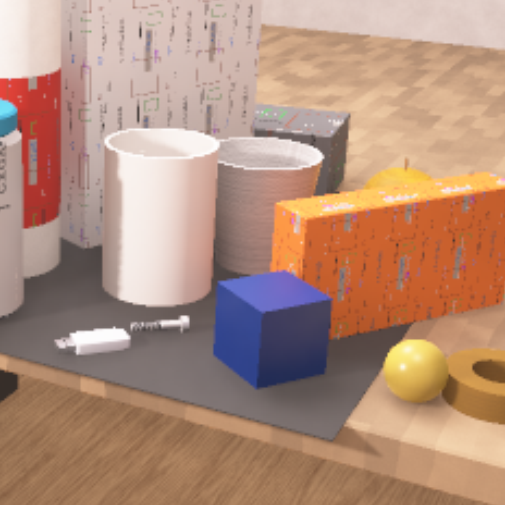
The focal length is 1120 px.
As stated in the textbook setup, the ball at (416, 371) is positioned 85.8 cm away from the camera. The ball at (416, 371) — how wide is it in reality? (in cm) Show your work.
Distance from the camera ~ 85.8 cm (as stated)
Edge pixels: (384, 371), (447, 371)
Size in pixels = 447 - 384 = 63 px
True size = distance from the camera * size in pixels / focal length = 85.8 * 63 / 1120 = 4.8 cm
